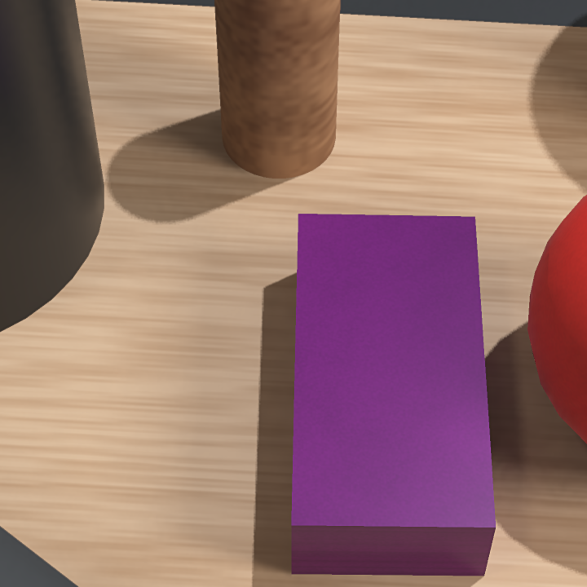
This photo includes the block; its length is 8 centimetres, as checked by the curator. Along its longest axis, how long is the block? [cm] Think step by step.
Physical size = 8.0 cm (as stated)
So the length is 8.0 cm.
